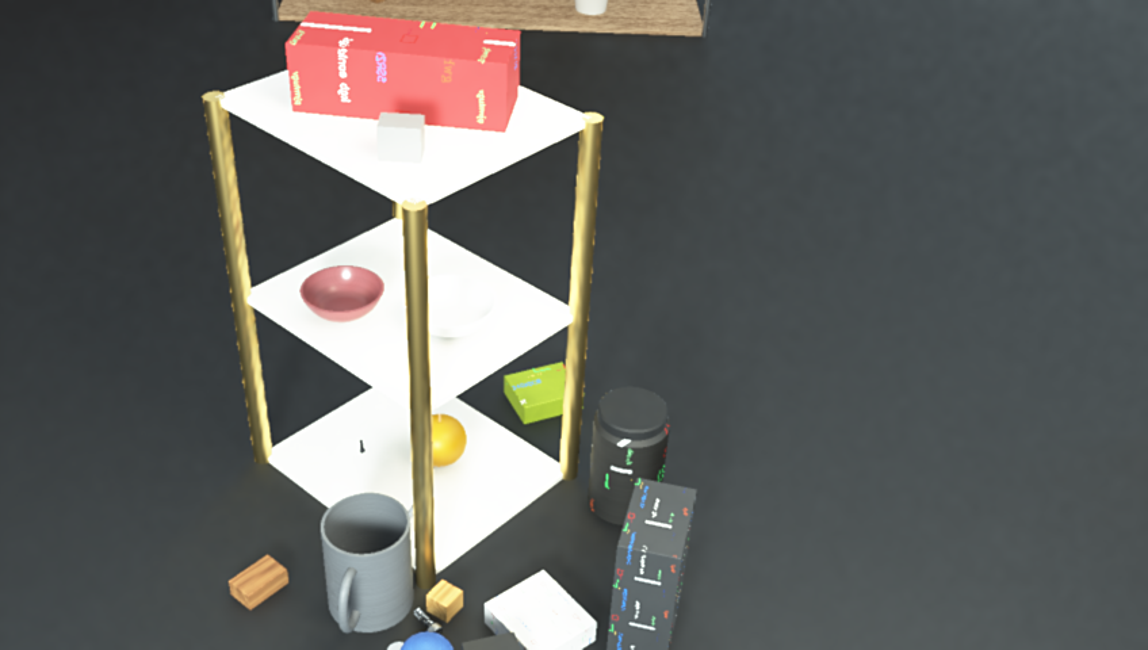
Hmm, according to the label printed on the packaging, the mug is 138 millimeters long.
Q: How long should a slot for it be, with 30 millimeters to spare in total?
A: 168 millimeters.
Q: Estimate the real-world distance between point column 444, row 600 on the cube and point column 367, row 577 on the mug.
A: 93 millimeters.
